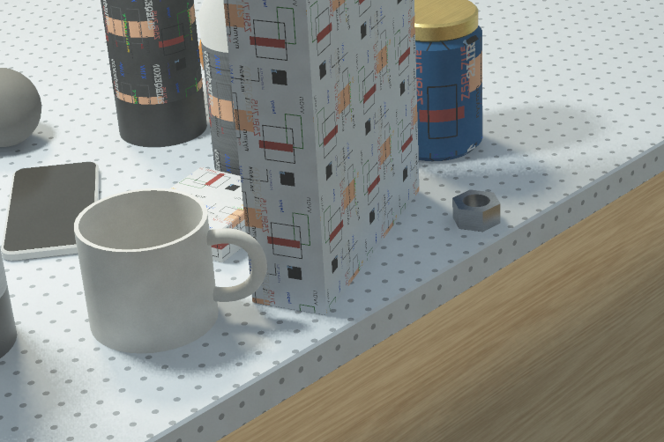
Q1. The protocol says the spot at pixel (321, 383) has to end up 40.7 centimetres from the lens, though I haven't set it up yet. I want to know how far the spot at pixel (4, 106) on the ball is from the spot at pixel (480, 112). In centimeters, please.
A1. 39.2 centimetres.

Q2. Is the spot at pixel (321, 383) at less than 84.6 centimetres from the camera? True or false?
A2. False.

